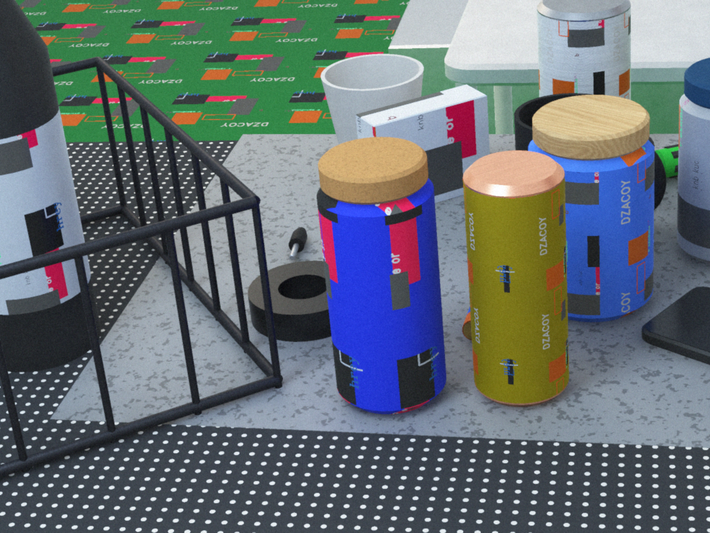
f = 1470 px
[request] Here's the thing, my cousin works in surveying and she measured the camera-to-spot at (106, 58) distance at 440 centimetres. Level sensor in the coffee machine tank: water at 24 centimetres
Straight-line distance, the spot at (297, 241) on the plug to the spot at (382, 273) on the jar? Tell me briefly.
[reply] It comes to 30.1 centimetres.
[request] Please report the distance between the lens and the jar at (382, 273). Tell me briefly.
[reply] It's 98.1 centimetres away.
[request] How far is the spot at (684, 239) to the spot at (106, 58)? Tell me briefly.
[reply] 340.9 centimetres
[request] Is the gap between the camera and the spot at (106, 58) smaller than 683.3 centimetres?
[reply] Yes
